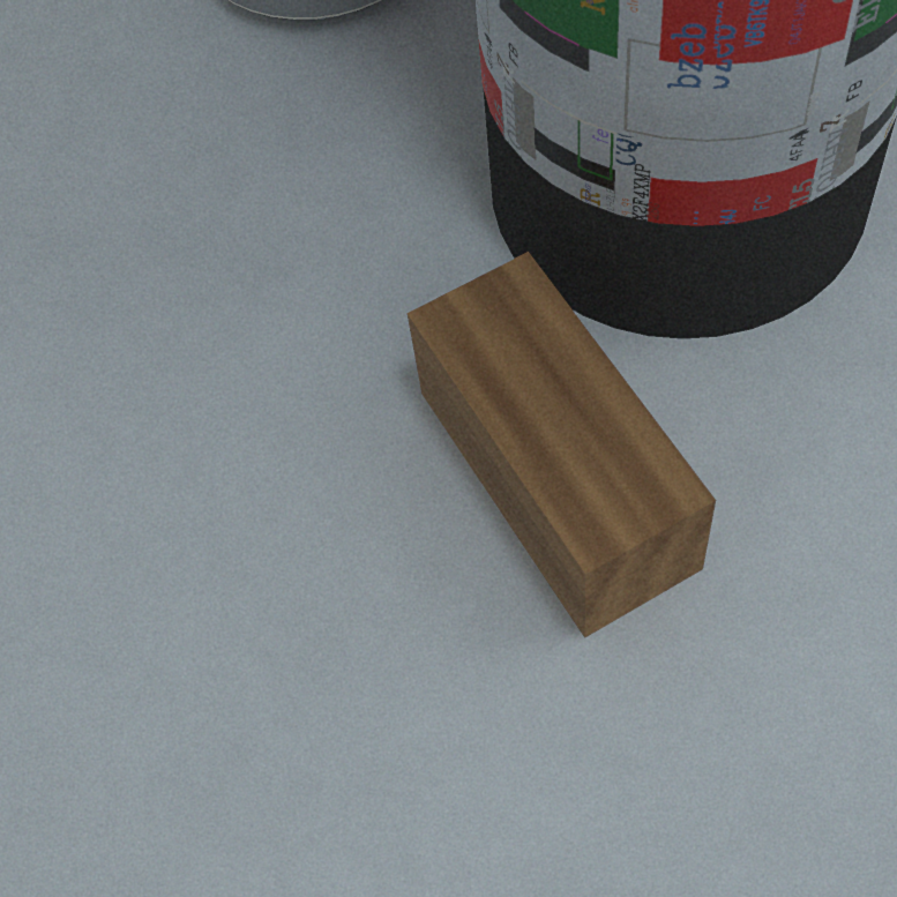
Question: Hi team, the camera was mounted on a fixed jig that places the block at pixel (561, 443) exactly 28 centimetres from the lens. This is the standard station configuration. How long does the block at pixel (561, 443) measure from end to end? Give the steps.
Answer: Depth: about 28.0 cm (given)
Endpoints: (461, 285), (664, 590)
Size in the image = sqrt((664 - 461)^2 + (590 - 285)^2) = 366 px
Focal length: about 1430 px
Actual size = depth * size in the image / focal length = 28.0 * 366 / 1430 = 7.2 cm
